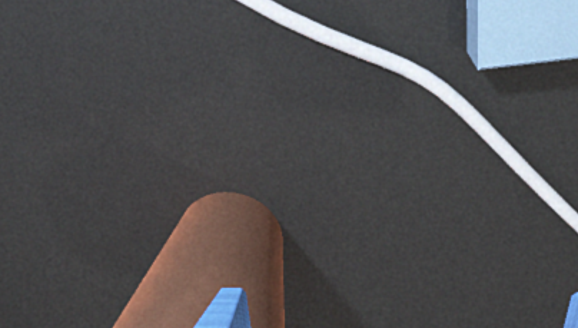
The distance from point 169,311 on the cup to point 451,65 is 5.5 in.
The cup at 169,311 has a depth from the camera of 7.5 in.
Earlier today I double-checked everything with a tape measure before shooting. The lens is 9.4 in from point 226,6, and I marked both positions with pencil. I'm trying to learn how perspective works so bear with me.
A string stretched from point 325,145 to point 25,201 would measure 5.4 in.
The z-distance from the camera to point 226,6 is 9.4 in.
